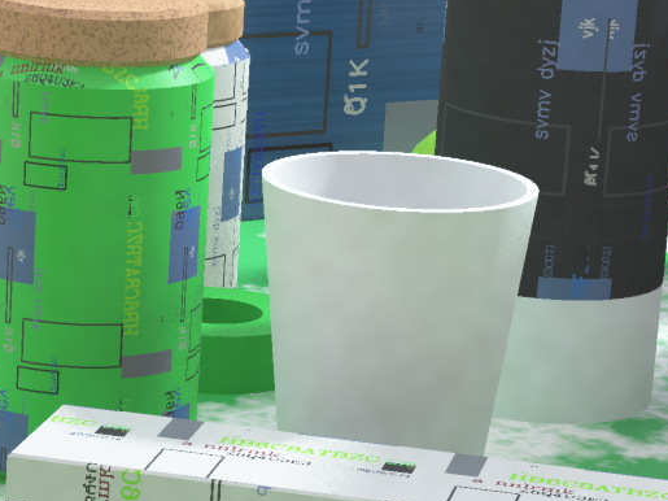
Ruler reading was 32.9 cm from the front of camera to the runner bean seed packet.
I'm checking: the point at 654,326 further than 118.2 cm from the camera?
no
